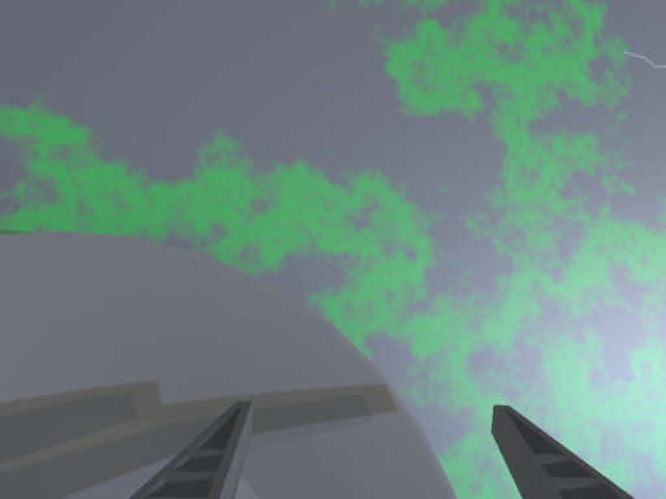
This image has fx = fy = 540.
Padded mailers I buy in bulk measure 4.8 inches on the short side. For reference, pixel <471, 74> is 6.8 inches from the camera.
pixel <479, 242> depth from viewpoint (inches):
6.4
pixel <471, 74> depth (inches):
6.8
